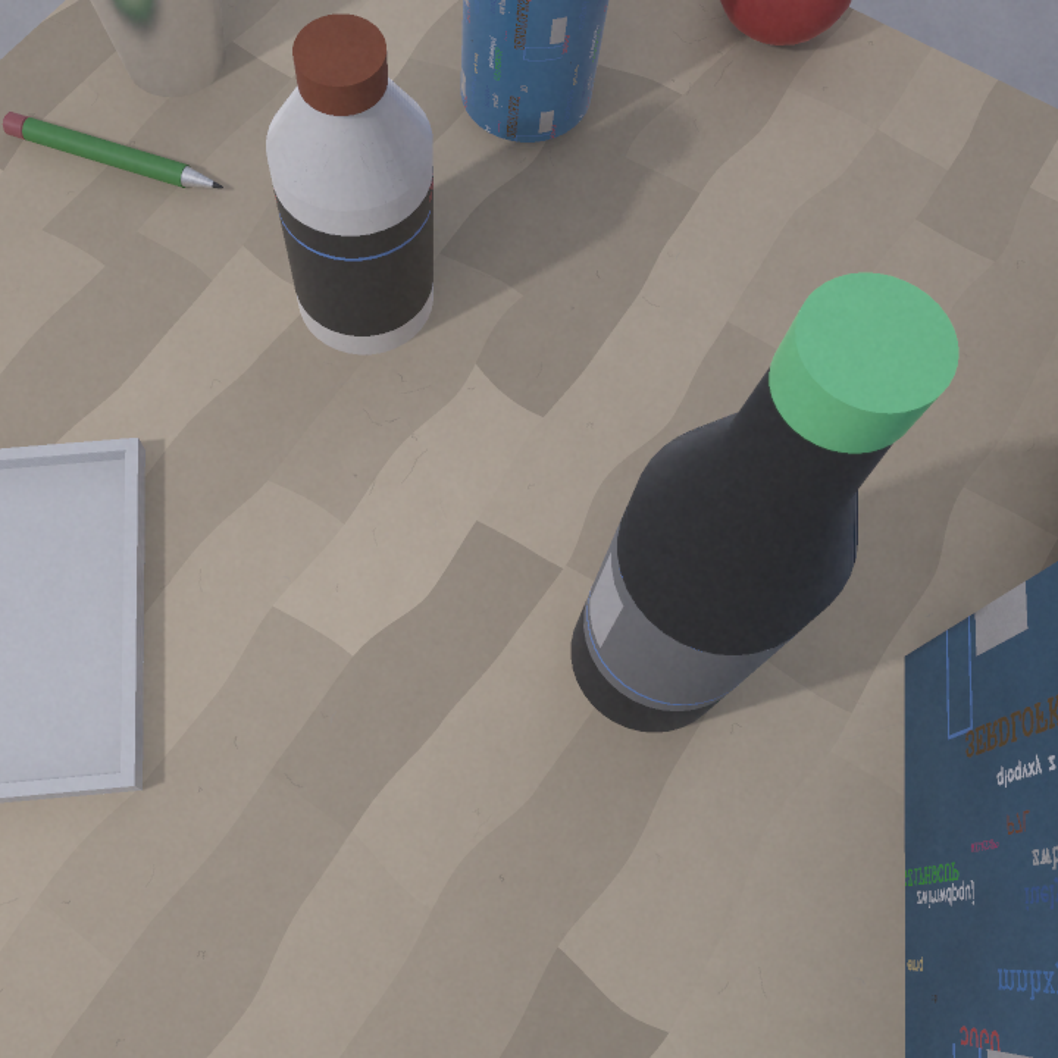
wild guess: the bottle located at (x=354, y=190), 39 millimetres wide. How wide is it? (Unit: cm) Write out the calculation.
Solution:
Distance from the camera ≈ 38.2 cm
Opposite edges: (272, 183), (432, 183)
Apparent span = 432 − 272 = 160 px
Focal length ≈ 1090 px
Physical span = distance from the camera × apparent span / focal length = 38.2 × 160 / 1090 = 5.6 cm
